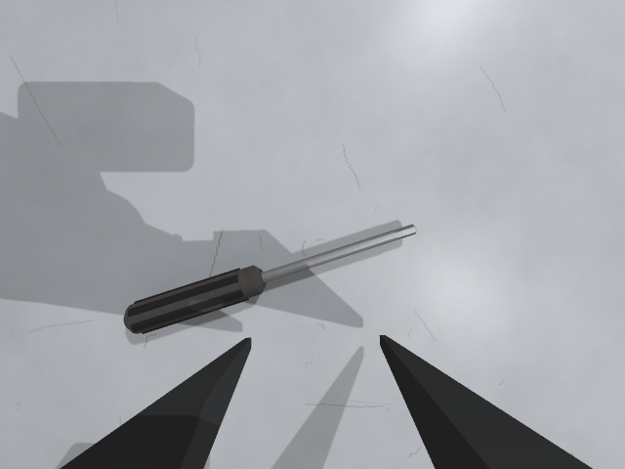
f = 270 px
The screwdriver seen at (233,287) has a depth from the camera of 12.4 cm.
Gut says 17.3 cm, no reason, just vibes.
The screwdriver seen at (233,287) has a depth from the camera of 12.4 cm.
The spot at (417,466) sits 14.7 cm from the camera.
